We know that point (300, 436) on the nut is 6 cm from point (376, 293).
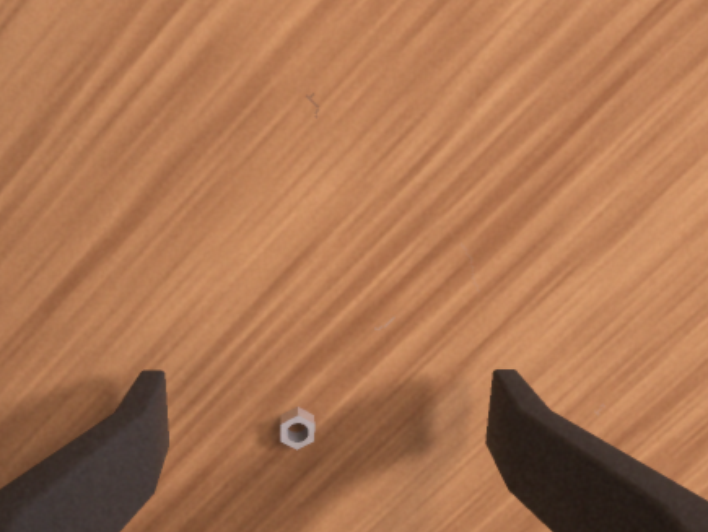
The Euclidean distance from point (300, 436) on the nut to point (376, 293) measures 6 cm.
